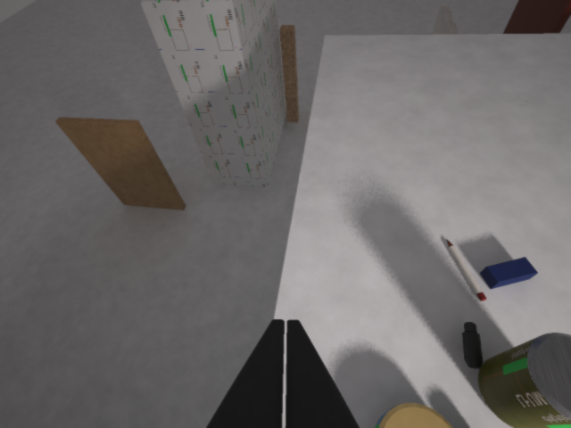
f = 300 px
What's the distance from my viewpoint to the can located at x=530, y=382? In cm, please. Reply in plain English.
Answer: The distance from the camera to the can located at x=530, y=382 is 26.4 centimetres.
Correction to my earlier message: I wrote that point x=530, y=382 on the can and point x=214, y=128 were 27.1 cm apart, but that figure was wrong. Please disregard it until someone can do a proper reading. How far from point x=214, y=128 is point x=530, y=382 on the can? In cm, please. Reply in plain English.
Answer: From point x=530, y=382 on the can to point x=214, y=128 it is 148.1 centimetres.
